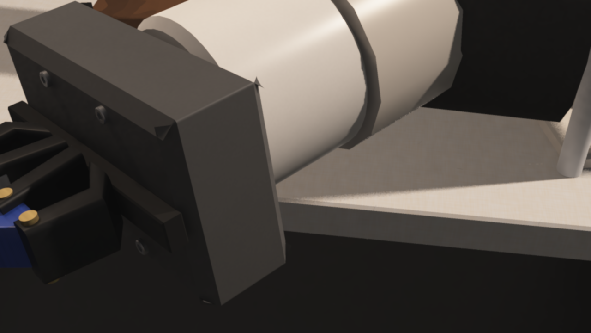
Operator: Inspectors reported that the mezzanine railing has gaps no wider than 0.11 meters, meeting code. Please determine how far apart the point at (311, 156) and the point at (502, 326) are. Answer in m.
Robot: I'd say 1.283 meters.
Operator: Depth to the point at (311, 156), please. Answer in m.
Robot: 0.252 meters from the camera.
